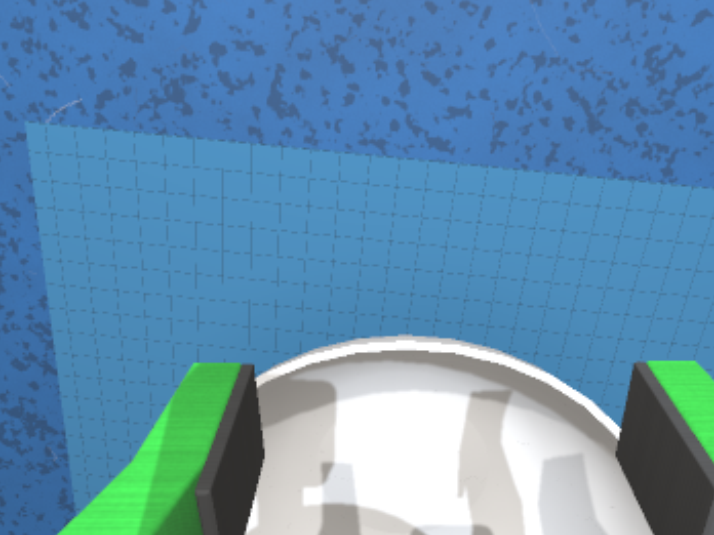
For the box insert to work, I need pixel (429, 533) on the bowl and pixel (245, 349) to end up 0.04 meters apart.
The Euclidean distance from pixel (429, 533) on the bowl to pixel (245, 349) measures 0.13 meters.
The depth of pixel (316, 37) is 0.22 meters.
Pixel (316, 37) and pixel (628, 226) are 0.14 meters apart.
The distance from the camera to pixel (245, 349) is 0.27 meters.
